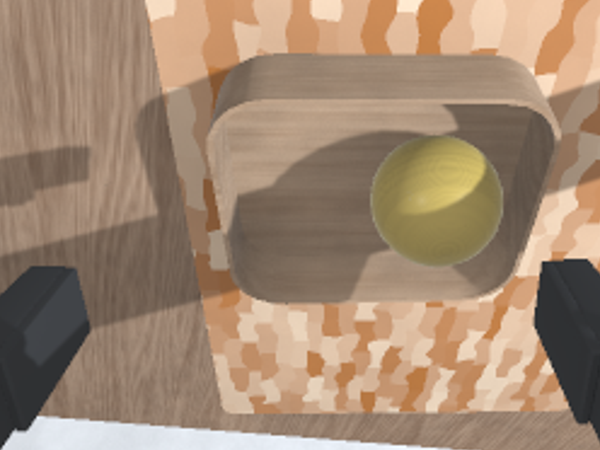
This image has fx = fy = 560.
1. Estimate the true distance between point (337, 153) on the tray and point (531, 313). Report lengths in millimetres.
187 millimeters
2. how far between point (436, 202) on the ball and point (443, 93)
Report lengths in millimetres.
42 millimeters
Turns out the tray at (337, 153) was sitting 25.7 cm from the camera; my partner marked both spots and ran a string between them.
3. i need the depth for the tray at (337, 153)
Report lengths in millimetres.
257 millimeters
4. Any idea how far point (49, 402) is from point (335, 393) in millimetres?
209 millimeters
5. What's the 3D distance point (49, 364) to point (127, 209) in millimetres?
188 millimeters
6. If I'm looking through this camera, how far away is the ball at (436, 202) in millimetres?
210 millimeters
